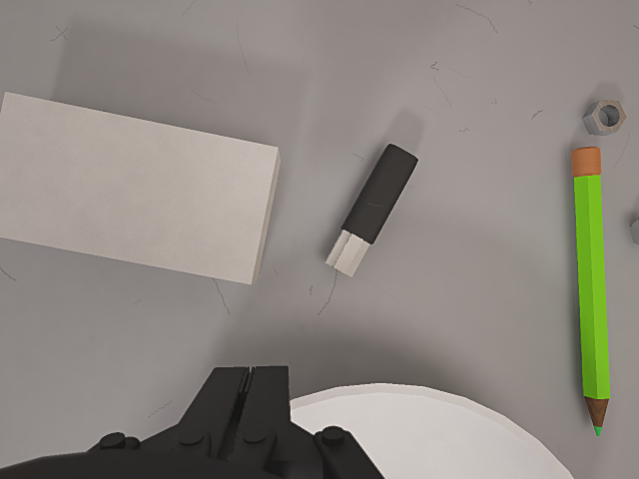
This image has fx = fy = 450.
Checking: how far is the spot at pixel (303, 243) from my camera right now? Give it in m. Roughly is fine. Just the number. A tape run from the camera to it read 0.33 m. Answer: 0.33
